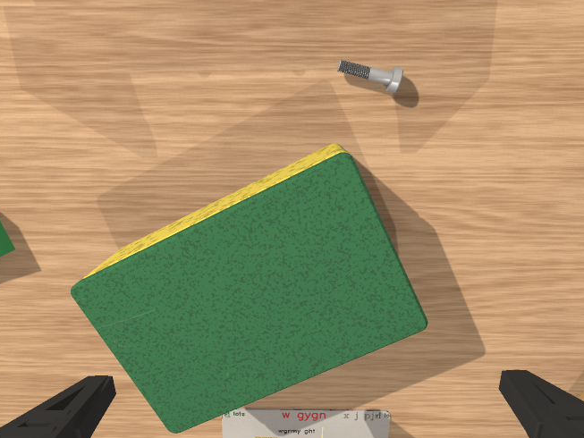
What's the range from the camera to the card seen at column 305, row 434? 20.4 cm
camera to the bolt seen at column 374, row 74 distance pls 15 cm
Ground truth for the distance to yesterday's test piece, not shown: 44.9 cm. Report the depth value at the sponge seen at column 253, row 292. 13.9 cm
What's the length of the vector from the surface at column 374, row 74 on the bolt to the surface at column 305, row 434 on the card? 17.7 cm
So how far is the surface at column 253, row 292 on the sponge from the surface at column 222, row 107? 7.6 cm
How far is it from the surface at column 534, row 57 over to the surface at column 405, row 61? 5.1 cm
